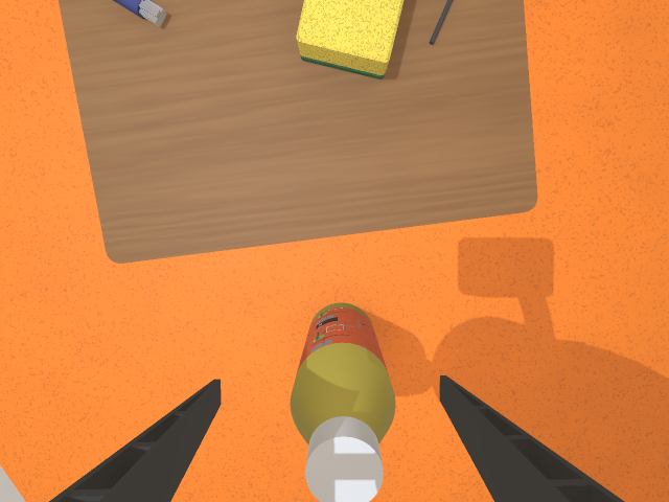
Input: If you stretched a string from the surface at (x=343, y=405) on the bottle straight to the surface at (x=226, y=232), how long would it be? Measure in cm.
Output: 18 centimeters
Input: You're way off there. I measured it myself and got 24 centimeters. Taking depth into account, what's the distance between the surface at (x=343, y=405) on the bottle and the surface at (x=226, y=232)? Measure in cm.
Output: 24 centimeters
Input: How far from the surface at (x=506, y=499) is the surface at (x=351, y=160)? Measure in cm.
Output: 30.7 centimeters
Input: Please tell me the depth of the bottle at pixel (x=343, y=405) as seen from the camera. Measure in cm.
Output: 19.3 centimeters
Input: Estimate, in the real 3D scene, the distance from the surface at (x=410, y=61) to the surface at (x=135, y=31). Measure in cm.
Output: 29.4 centimeters
